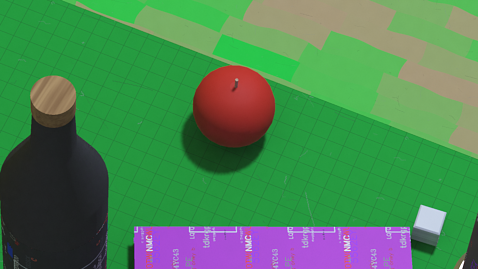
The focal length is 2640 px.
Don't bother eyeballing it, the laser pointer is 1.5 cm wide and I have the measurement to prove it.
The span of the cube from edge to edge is 2 cm.
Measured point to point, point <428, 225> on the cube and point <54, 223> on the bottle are 34 cm apart.
